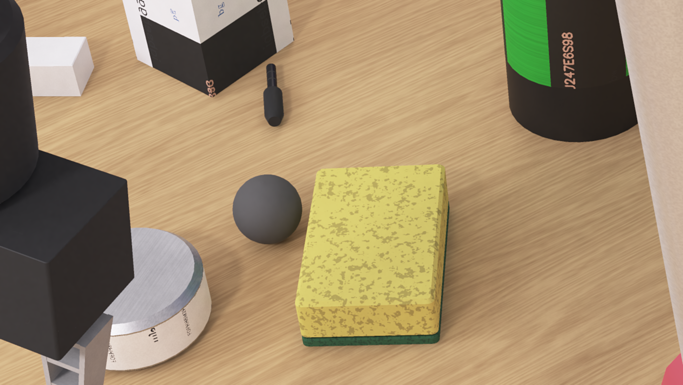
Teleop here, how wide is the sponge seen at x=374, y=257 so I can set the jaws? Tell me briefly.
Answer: Approximately 7.8 cm.
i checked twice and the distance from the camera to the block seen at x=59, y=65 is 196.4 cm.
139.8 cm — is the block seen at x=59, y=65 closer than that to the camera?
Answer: no
